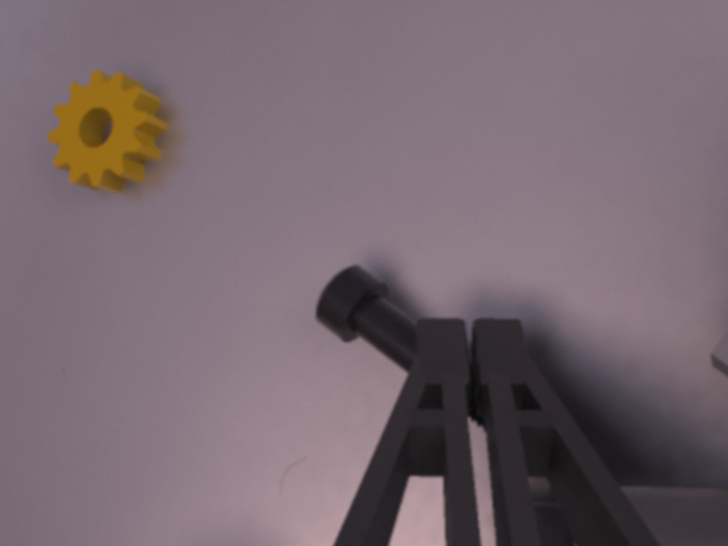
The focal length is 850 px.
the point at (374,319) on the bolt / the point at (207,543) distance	5.6cm
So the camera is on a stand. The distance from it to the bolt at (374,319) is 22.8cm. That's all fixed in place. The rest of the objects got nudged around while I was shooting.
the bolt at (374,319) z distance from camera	22.8cm
